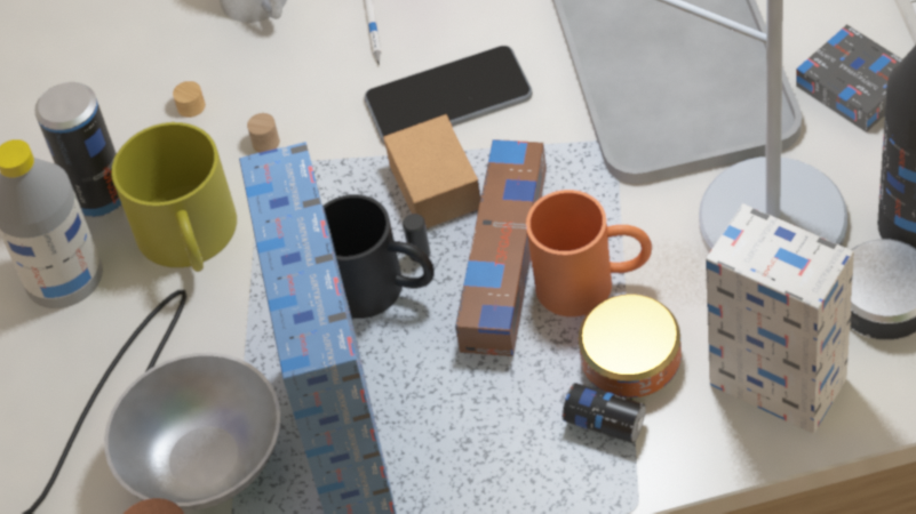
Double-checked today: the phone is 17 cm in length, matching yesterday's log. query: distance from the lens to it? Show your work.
Physical size = 17.0 cm (from the question)
Endpoints: (373, 119), (523, 70)
Apparent size = sqrt((523 - 373)^2 + (119 - 70)^2) = 158 px
Focal length: about 2100 px
Depth = focal length * physical size / apparent size = 2100 * 17.0 / 158 = 225.9 cm
